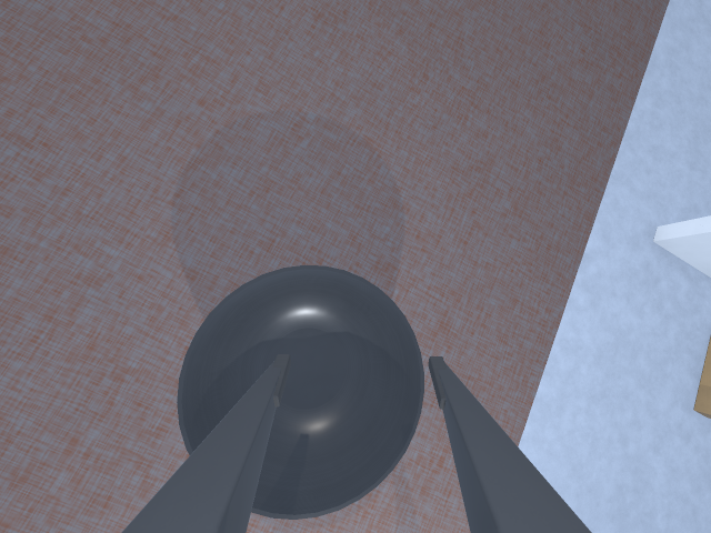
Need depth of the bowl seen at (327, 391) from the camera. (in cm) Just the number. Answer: 27.7
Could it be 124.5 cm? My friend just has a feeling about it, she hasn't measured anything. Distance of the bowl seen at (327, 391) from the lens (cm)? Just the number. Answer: 27.7
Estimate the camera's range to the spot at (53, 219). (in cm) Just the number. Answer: 25.4
